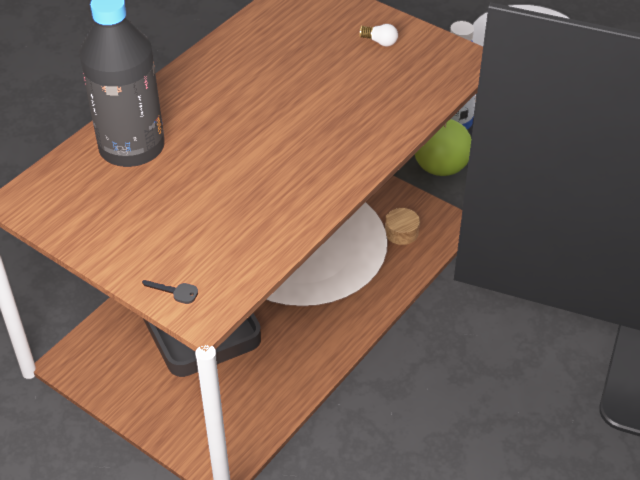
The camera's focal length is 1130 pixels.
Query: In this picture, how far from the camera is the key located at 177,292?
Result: About 39.5 inches from the camera.
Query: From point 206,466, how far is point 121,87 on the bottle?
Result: They're about 16.1 inches apart.
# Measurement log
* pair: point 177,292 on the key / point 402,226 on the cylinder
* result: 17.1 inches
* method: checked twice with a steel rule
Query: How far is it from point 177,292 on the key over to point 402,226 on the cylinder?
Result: The stated value is 17.1 inches.
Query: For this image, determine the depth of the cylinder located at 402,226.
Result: 52.6 inches.
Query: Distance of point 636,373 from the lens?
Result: 47.8 inches.
